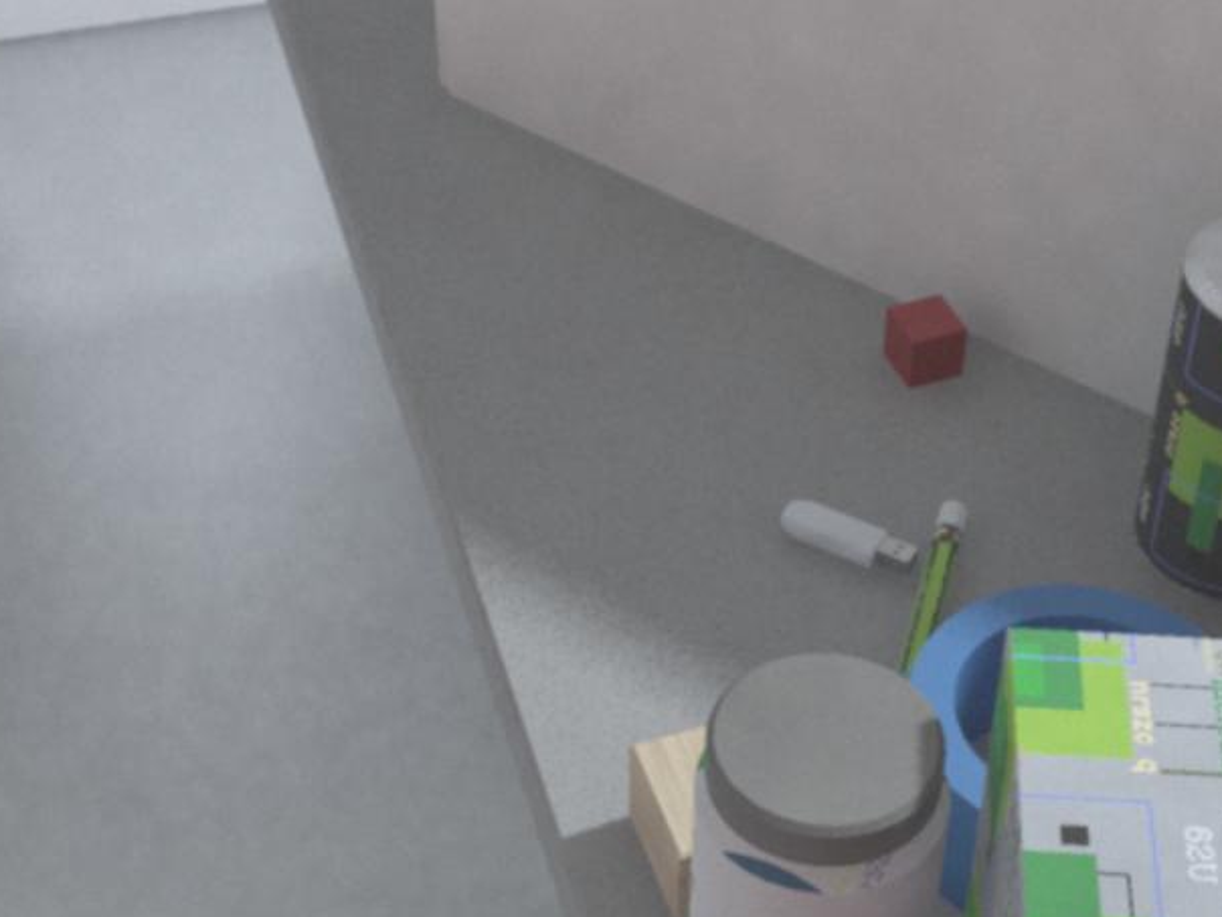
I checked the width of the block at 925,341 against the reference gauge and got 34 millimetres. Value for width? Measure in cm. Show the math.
True size = 3.4 cm (from the question)
There's nothing to calculate: the width is 3.4 cm.
